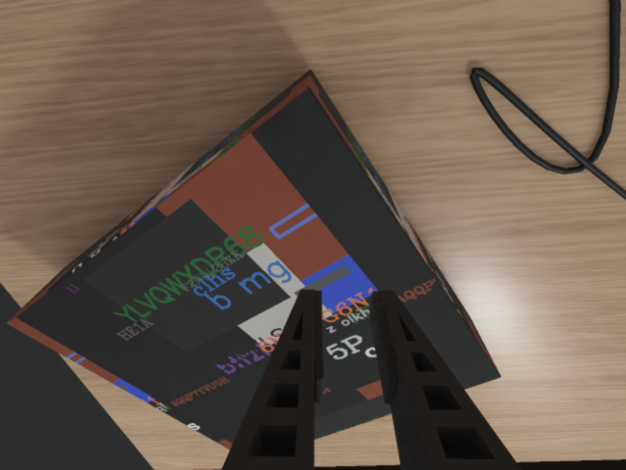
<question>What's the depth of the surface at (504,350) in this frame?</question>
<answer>Approximately 24.4 cm</answer>
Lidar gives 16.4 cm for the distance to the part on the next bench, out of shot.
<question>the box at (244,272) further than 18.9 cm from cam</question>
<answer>No</answer>
